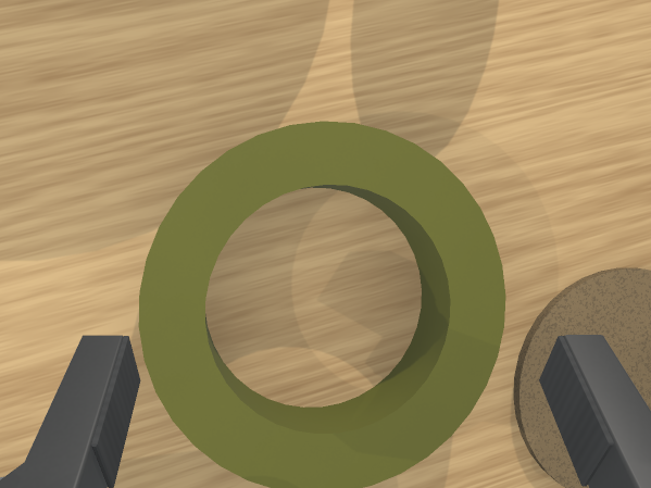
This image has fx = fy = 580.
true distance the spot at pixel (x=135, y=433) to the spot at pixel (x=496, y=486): 13.2cm.
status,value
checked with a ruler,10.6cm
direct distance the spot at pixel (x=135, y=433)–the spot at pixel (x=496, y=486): 10.6cm.
